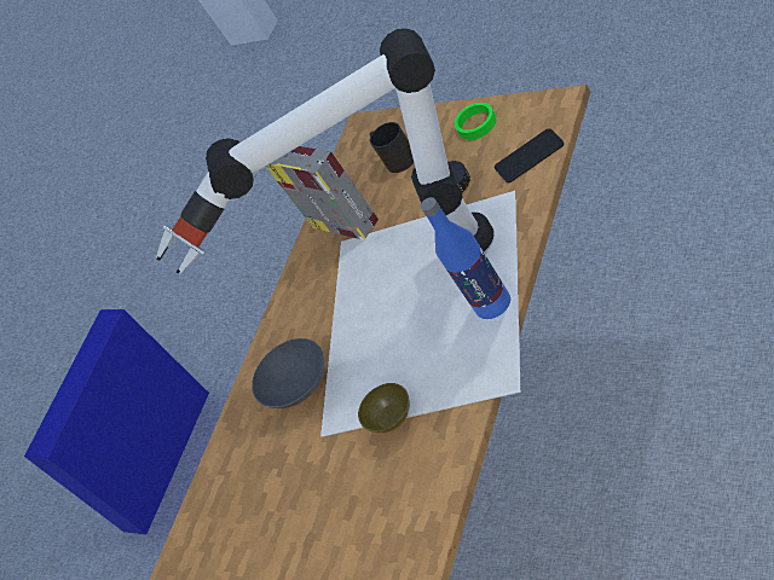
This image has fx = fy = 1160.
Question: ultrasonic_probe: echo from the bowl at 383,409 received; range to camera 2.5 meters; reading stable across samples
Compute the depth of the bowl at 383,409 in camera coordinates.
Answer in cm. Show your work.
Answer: Distance from the camera ≈ 250.0 cm (your figure)
Answer: 250.0 cm
